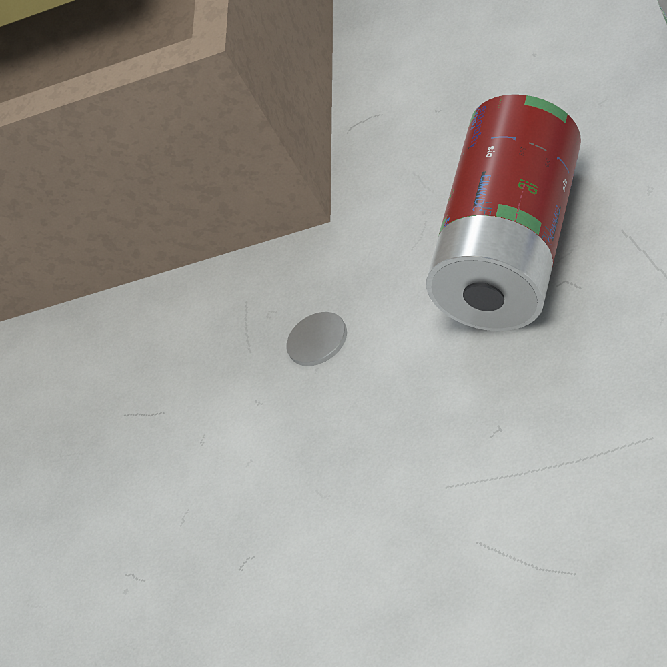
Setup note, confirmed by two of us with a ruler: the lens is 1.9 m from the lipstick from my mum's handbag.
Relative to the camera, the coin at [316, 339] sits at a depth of 0.588 m.
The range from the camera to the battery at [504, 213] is 0.546 m.
